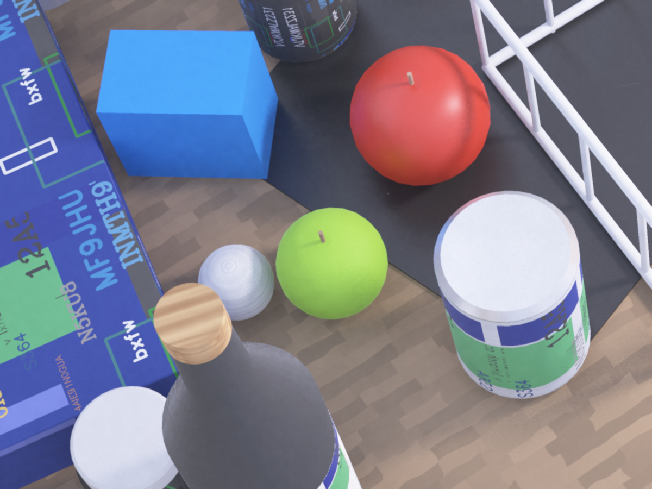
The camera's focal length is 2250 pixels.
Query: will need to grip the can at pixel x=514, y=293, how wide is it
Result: 2.9 inches
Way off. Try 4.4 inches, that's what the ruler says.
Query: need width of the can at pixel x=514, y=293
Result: 4.4 inches
